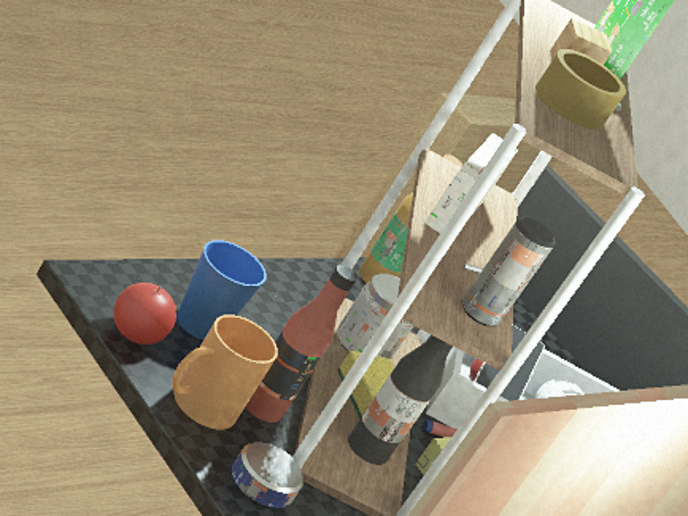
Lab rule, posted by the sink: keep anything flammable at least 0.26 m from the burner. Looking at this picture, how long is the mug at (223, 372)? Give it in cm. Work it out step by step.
Distance ≈ 228.7 cm
Opposite edges: (190, 417), (253, 324)
Size in pixels = sqrt((253 - 190)^2 + (417 - 324)^2) = 112 px
Focal length ≈ 1830 px
Actual size = distance * size in pixels / focal length = 228.7 * 112 / 1830 = 14.0 cm
